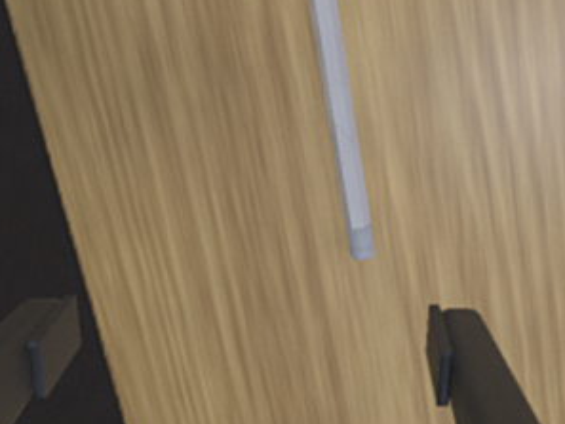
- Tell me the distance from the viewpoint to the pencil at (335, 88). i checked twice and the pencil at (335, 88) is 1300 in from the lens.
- That 1300 in doesn't fit this picture. I'd estimate 9.5 in.
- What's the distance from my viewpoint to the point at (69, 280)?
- 22.4 in
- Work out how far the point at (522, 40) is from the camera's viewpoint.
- 9.4 in
